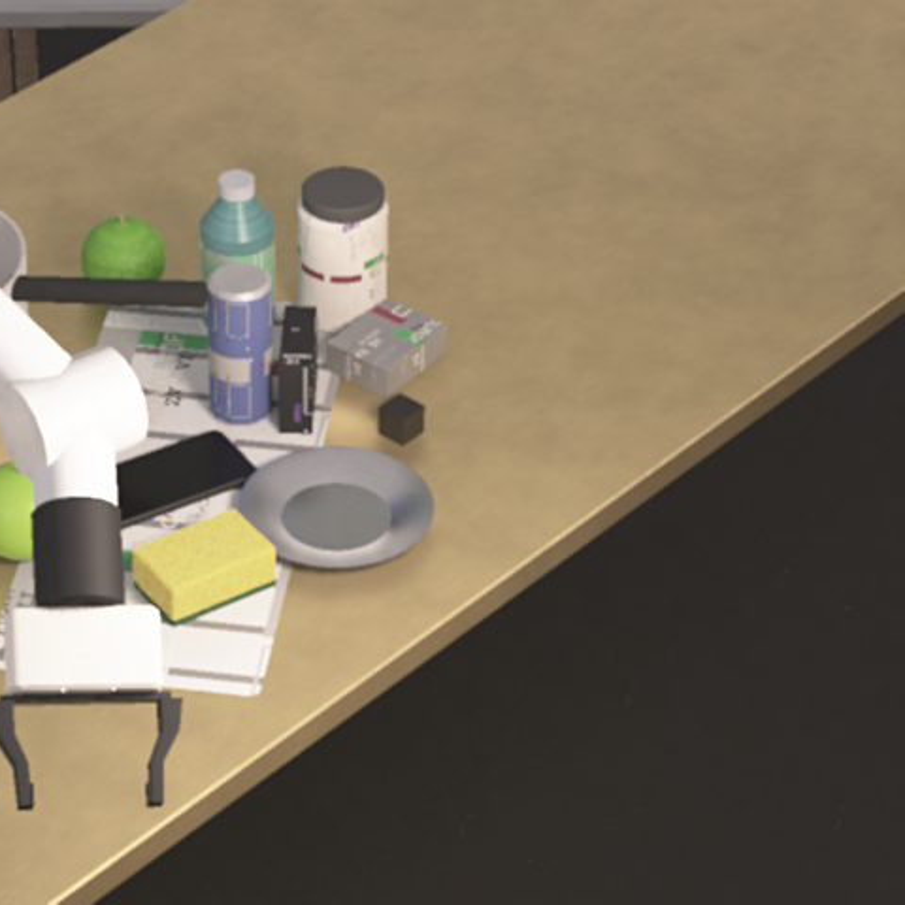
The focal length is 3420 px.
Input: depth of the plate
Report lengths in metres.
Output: 2.76 m.
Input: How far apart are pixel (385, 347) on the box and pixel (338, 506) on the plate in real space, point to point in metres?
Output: My estimate is 0.19 m.
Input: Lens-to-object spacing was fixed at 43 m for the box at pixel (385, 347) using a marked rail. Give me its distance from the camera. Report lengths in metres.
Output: I think there's been a mix-up: it looks like 2.88 m, not 43 m.
